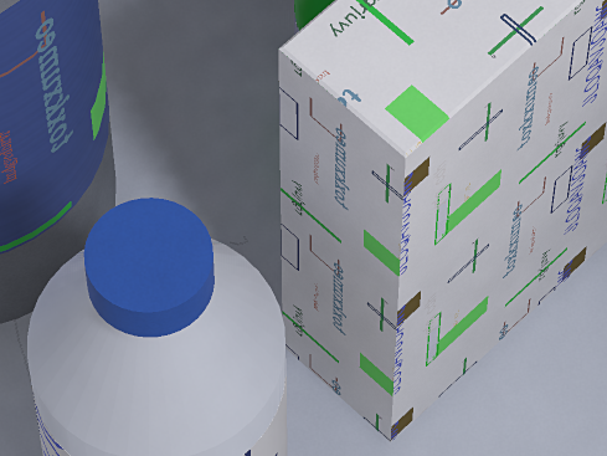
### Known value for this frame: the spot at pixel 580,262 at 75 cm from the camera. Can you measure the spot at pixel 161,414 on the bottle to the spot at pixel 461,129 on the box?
7.6 cm.

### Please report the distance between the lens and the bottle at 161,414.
63.6 cm.

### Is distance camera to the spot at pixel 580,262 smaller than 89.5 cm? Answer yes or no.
Yes.

